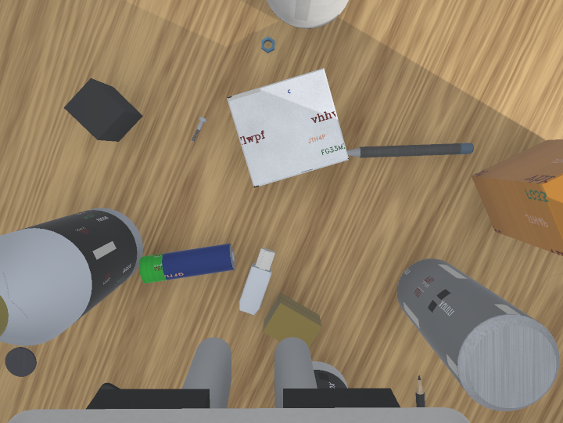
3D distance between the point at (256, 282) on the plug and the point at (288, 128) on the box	5 inches
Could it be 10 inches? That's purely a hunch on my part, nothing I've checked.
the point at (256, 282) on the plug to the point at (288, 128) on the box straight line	5 inches
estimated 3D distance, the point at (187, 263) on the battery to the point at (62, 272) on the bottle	4 inches
